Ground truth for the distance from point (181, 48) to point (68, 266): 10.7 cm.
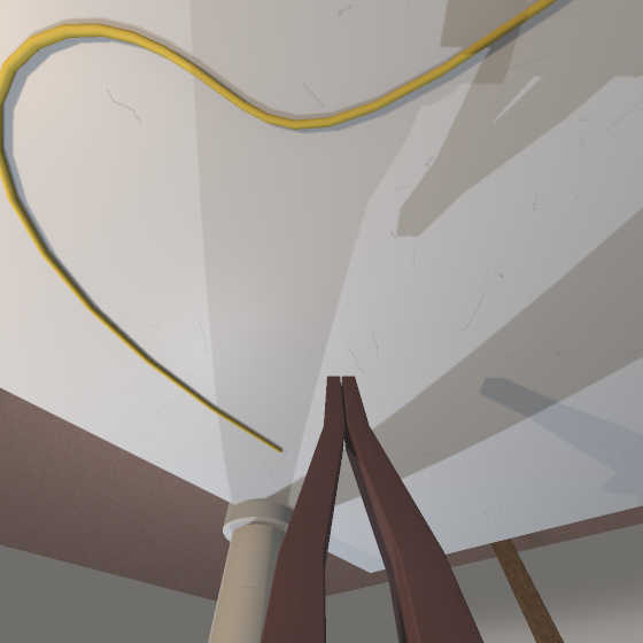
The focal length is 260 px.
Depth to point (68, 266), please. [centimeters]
12.4
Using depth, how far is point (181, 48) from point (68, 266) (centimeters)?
10.7
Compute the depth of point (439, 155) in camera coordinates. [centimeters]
10.3
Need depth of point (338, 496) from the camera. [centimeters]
25.3
